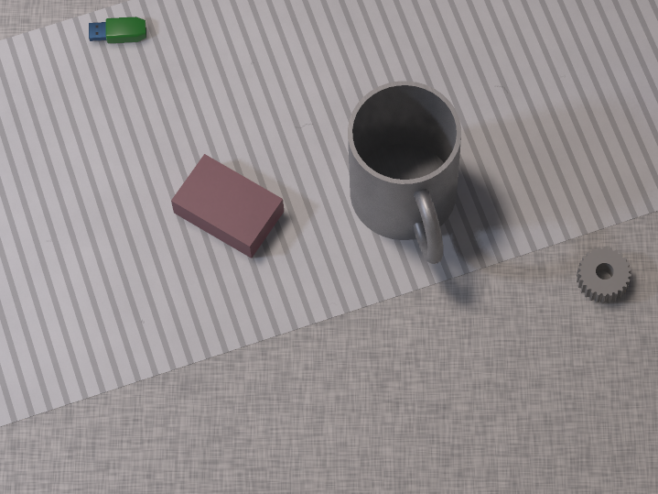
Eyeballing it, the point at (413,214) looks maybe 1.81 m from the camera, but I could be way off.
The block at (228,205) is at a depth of 1.41 m.
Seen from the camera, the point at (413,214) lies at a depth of 1.38 m.
